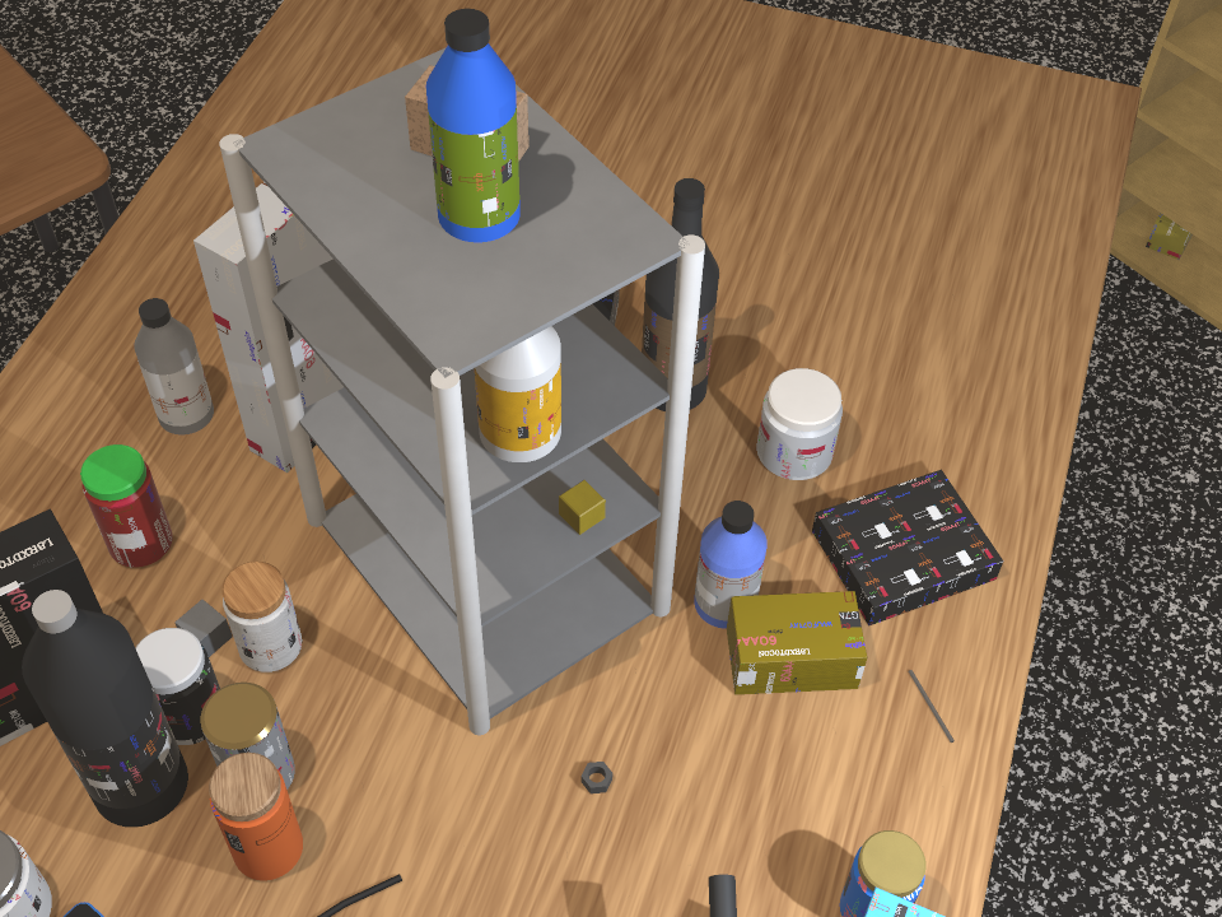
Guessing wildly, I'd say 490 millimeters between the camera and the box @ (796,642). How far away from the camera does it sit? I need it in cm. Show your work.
True size ≈ 12.9 cm
Edge pixels: (729, 645), (863, 639)
Size in pixels = √((863 - 729)² + (645 - 639)²) = 134 px
Focal length ≈ 1550 px
Distance = focal length · true size / size in pixels = 1550 · 12.9 / 134 = 149.2 cm
